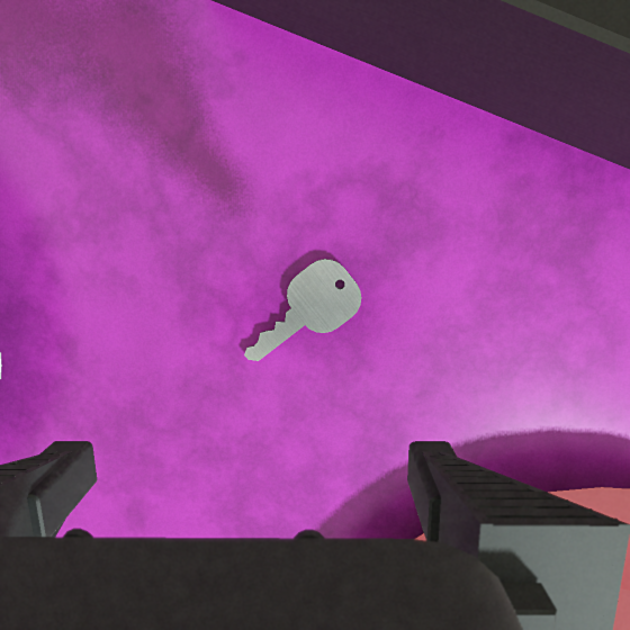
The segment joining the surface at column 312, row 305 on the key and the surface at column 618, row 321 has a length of 12.3 cm.
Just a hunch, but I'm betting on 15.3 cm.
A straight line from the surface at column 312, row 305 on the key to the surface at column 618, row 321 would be 12.3 cm long.
